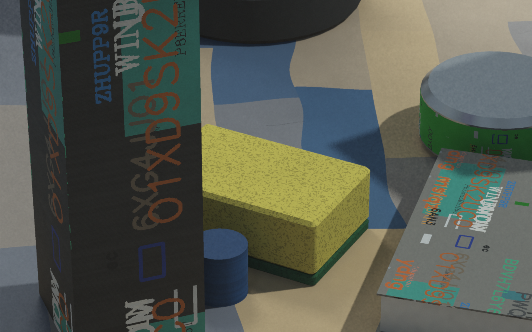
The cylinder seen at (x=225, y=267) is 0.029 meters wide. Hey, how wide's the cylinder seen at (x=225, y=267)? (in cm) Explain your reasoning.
Actual size ≈ 2.9 cm (your figure)
So the width is 2.9 cm.
